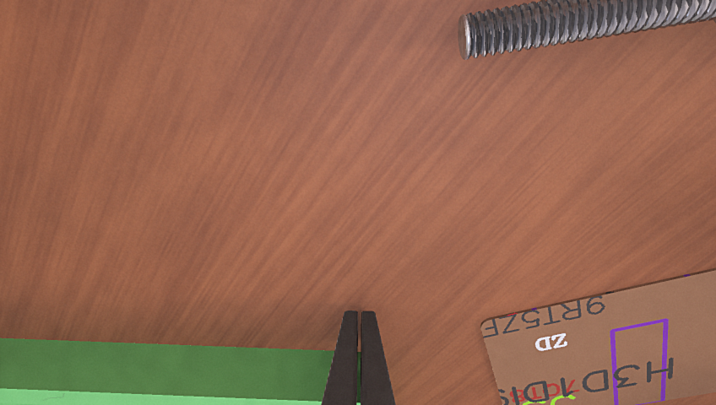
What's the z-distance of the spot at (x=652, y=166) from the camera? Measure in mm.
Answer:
~87 millimeters
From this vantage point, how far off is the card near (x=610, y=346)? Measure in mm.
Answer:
~114 millimeters
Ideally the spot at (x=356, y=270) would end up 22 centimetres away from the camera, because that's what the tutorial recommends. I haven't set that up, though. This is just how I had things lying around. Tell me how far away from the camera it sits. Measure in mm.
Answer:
~104 millimeters
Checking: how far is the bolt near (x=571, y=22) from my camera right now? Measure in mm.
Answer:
~64 millimeters
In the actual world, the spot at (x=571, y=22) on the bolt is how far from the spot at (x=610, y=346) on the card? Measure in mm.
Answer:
~97 millimeters
